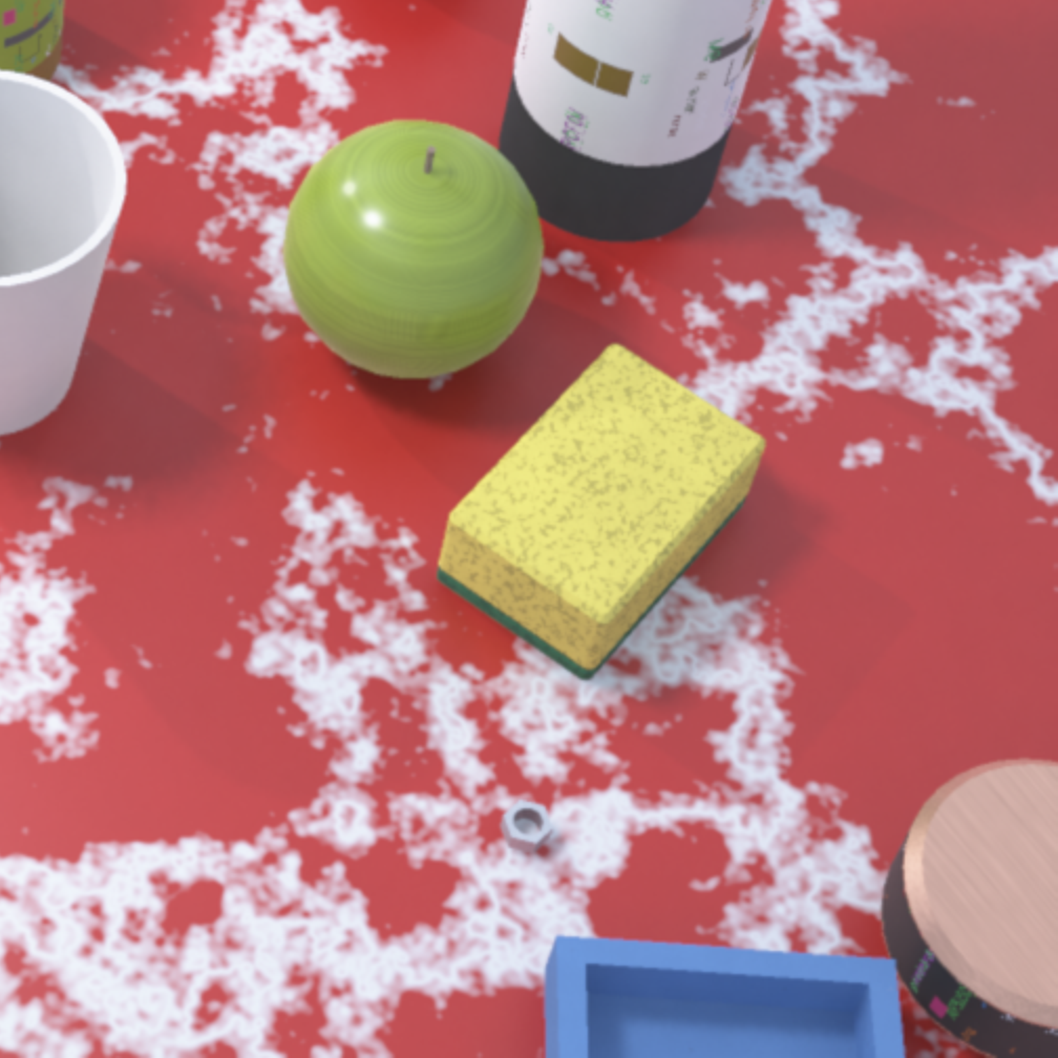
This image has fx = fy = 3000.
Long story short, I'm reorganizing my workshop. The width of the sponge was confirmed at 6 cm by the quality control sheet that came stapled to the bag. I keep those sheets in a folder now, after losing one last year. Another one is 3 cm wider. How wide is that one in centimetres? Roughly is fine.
9 cm
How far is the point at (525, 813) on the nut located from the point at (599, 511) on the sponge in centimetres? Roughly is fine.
Roughly 9 cm
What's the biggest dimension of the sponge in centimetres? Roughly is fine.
Roughly 9 cm
